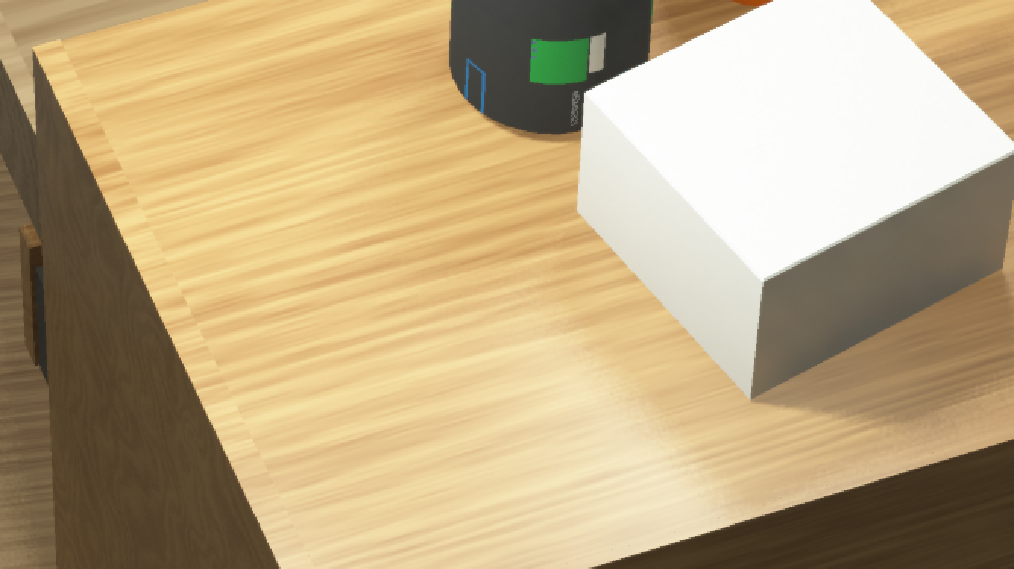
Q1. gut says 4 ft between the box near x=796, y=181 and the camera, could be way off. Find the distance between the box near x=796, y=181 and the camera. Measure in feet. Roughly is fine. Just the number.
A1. 5

